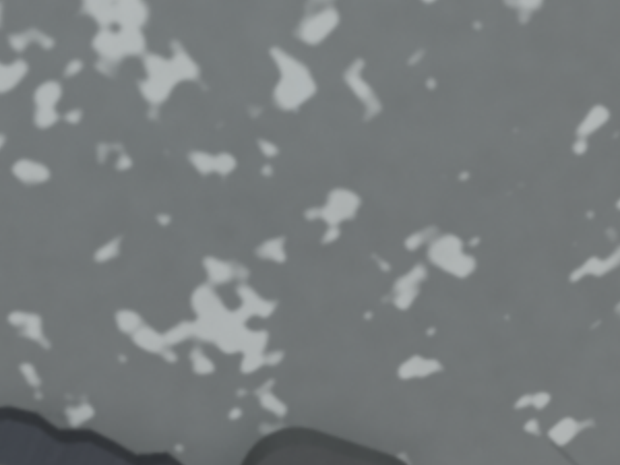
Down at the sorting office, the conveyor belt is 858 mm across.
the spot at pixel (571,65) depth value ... 131 mm
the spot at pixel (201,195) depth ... 129 mm
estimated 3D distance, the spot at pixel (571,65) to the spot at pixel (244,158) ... 38 mm
